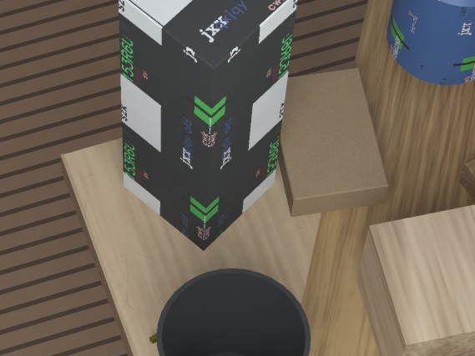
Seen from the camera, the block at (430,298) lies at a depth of 100.8 cm.
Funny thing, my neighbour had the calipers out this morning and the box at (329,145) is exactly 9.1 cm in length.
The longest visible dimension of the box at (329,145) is 9.1 cm.
